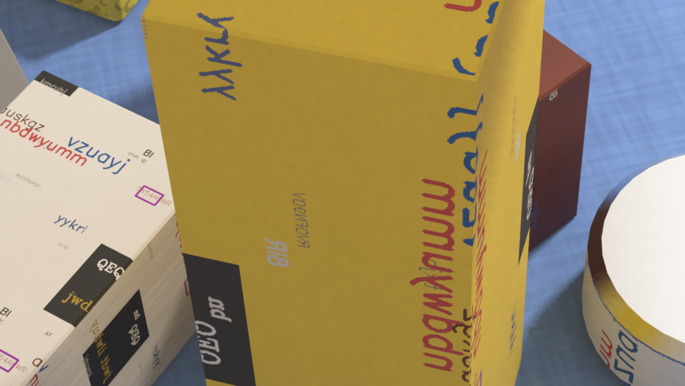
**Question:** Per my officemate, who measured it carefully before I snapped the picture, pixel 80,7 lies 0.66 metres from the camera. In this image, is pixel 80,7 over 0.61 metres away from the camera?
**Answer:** yes

